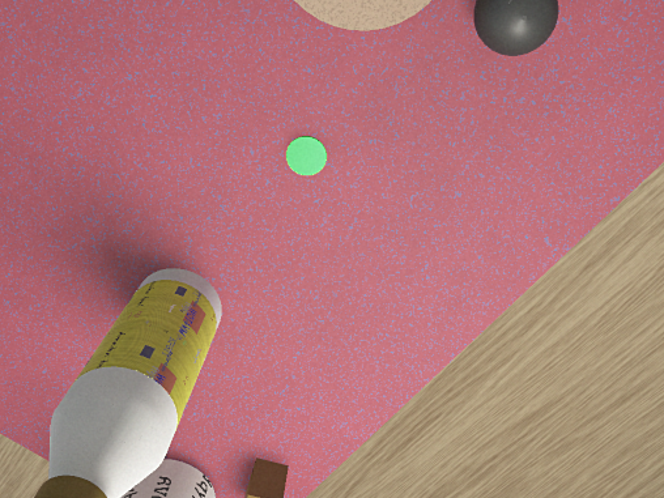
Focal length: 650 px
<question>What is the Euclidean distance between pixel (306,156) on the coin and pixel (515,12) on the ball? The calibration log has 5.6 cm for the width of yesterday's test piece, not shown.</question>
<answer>Just about 13.5 cm.</answer>
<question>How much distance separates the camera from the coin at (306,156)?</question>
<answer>36.4 cm.</answer>
